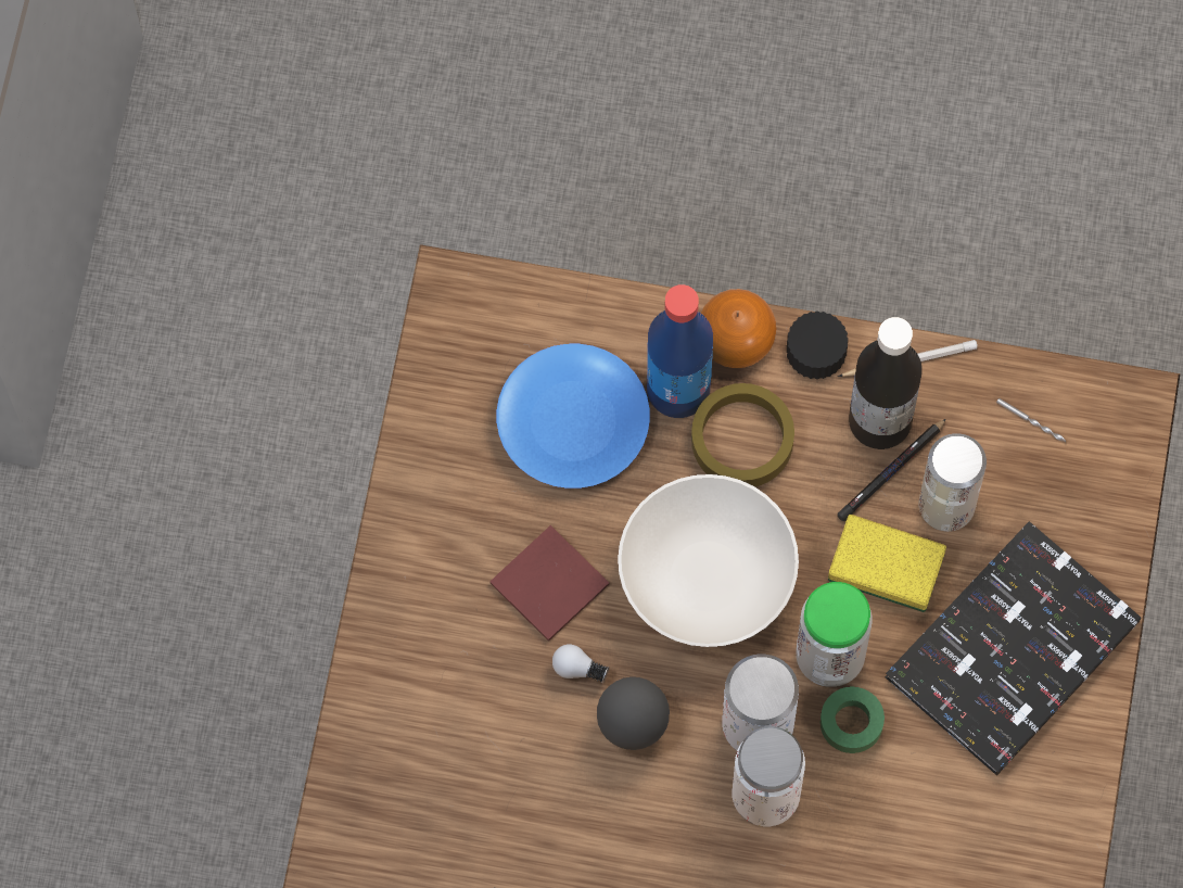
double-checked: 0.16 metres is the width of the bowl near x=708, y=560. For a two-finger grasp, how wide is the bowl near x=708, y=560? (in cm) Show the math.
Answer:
True size = 16.0 cm (your figure)
So the width is 16.0 cm.
